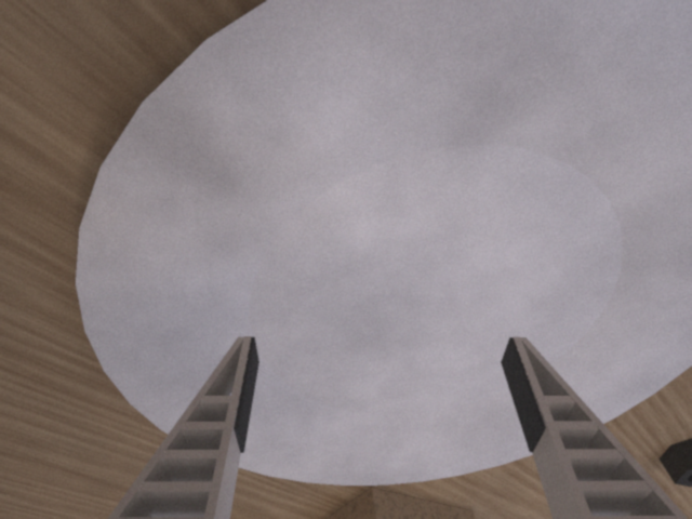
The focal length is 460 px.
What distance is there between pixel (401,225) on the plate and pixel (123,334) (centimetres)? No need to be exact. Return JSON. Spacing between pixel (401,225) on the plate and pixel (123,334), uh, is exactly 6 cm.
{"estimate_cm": 6}
